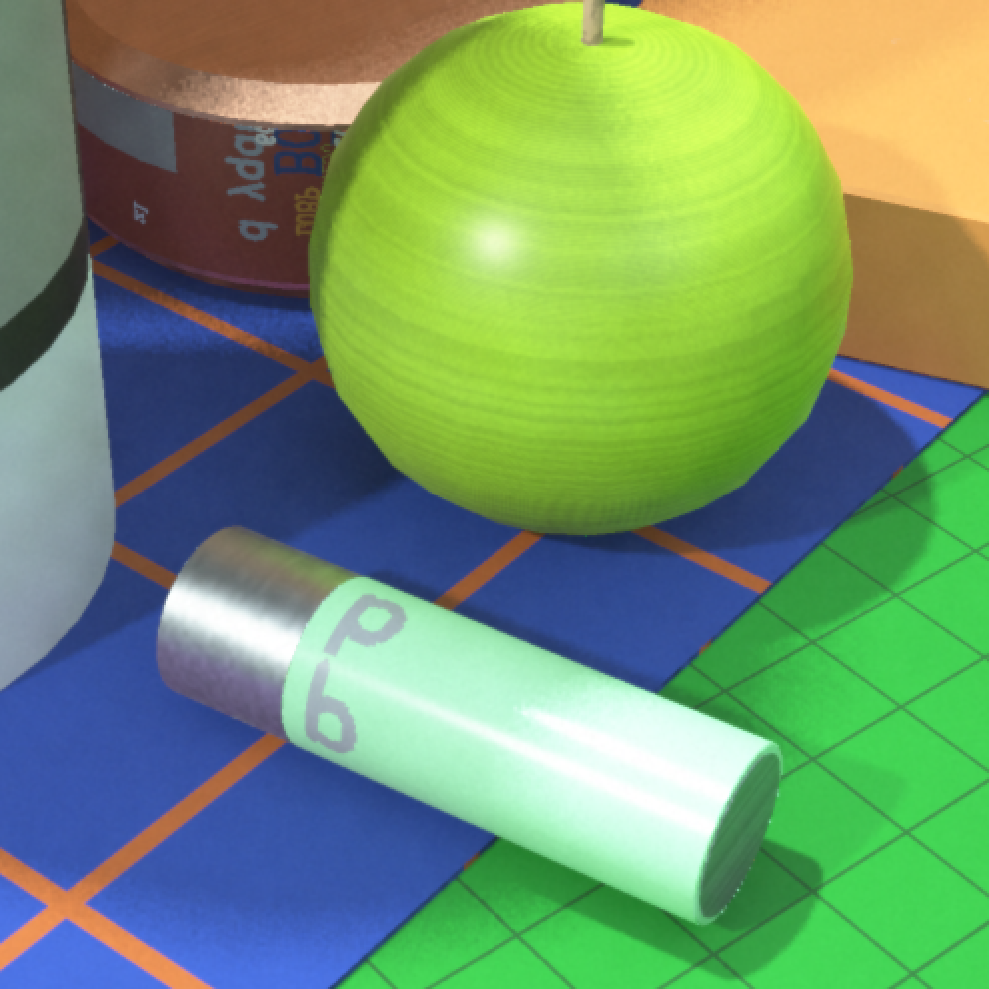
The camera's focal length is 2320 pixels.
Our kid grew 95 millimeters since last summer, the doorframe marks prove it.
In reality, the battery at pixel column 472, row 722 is 20 millimeters wide.
